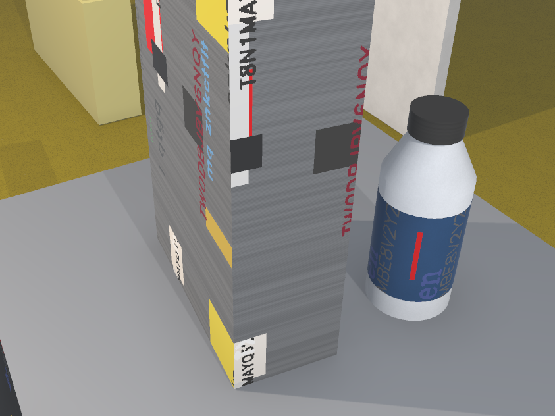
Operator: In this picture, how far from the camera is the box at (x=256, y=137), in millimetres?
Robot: 287 millimetres
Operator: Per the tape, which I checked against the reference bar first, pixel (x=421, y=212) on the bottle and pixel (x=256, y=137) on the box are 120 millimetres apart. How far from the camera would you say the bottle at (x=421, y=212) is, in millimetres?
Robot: 364 millimetres
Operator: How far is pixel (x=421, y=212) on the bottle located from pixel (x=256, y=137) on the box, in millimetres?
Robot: 120 millimetres
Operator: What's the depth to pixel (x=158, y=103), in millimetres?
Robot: 376 millimetres
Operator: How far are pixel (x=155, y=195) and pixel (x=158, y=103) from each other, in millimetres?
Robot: 78 millimetres
